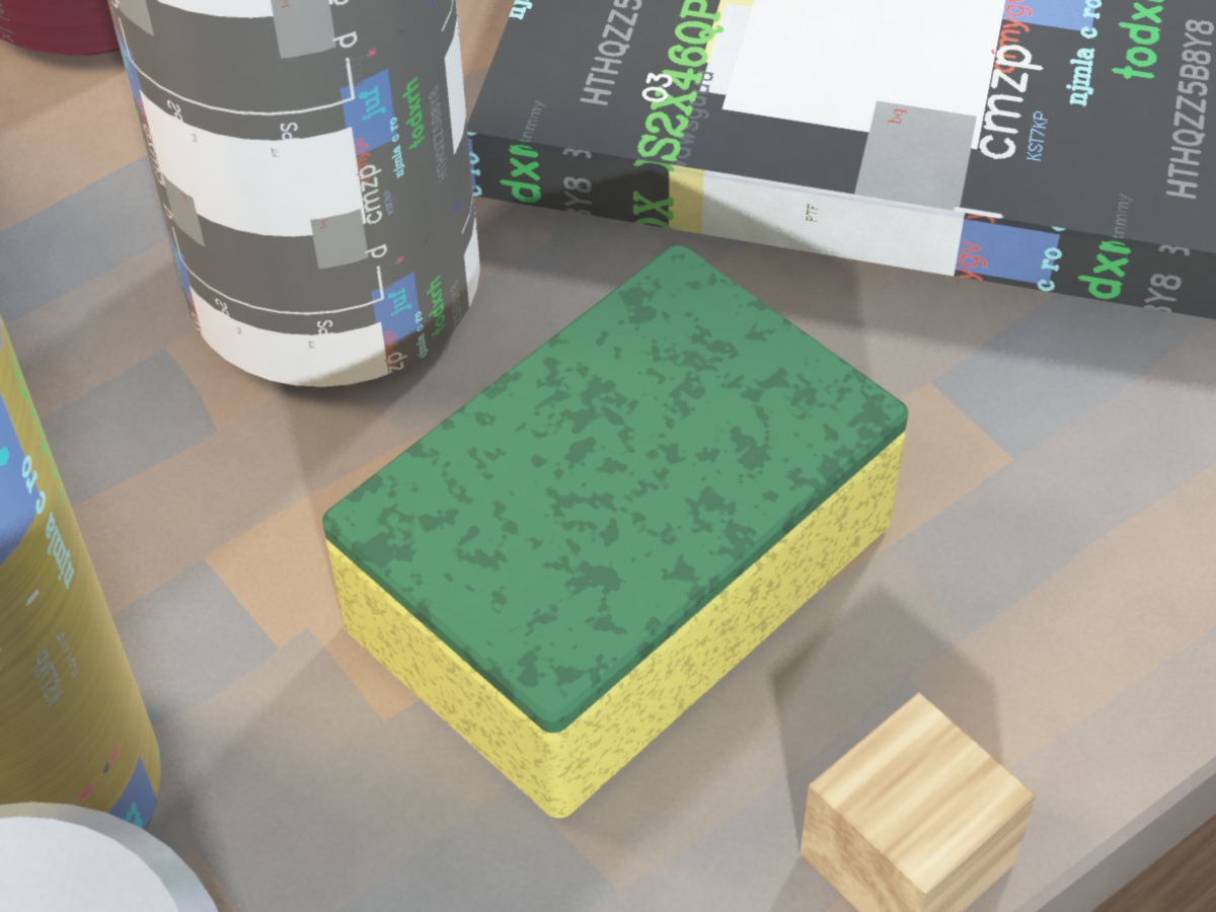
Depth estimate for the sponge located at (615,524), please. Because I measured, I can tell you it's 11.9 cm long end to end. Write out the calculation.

Physical span ≈ 11.9 cm (as stated)
Edges: (414, 693), (810, 336)
Span in pixels = sqrt((810 - 414)^2 + (693 - 336)^2) = 533 px
Focal length ≈ 2160 px
Depth = focal length * physical span / span in pixels = 2160 * 11.9 / 533 = 48.2 cm
